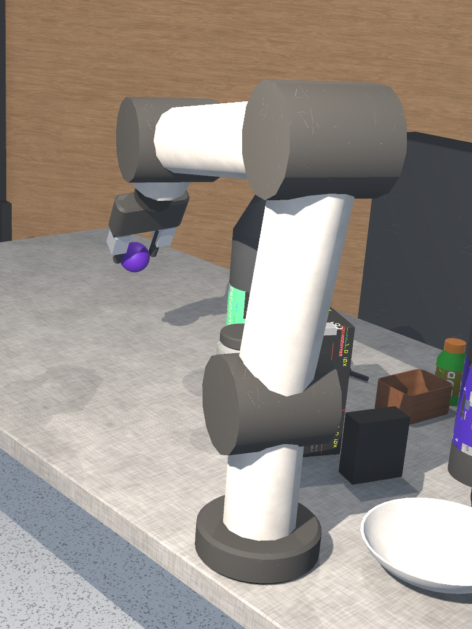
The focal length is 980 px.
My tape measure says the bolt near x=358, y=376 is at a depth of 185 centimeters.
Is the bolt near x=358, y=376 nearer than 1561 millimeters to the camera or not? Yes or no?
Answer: No
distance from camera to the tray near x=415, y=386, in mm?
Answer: 1792 millimeters
